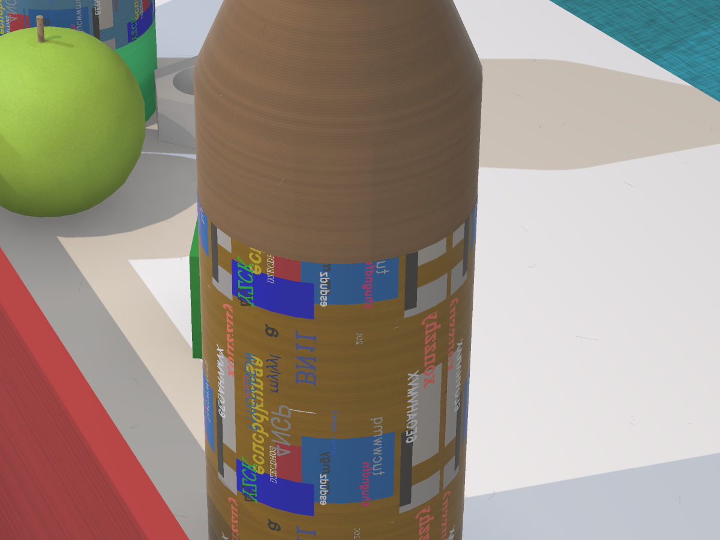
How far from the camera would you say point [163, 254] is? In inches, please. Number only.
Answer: 34.9
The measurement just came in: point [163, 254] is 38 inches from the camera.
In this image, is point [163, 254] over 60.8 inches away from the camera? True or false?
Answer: false
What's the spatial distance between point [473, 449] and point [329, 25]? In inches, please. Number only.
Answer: 10.4
